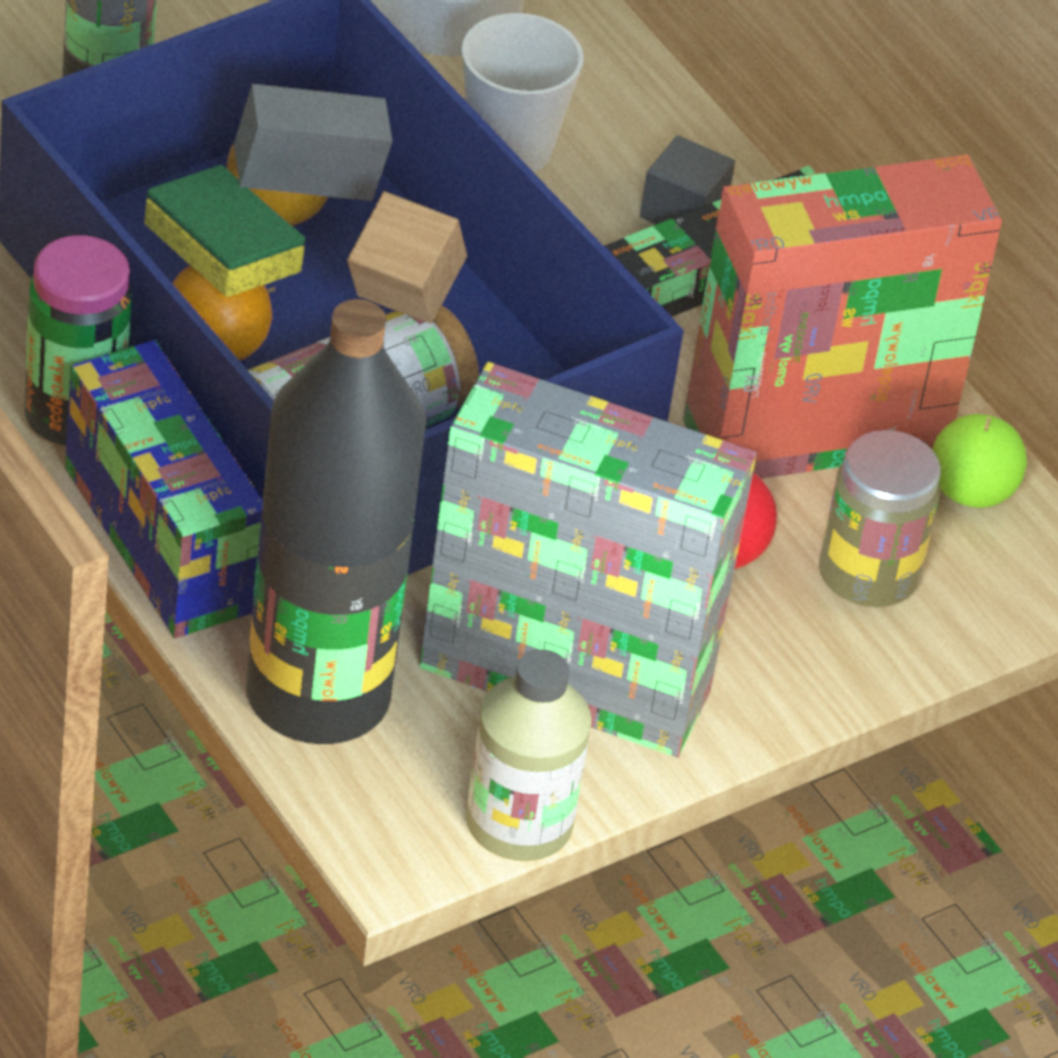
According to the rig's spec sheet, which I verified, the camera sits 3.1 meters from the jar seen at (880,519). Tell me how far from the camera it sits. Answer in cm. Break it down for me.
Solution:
Distance from the camera ≈ 310.0 cm, as given
There's nothing to calculate: the depth is 310.0 cm.
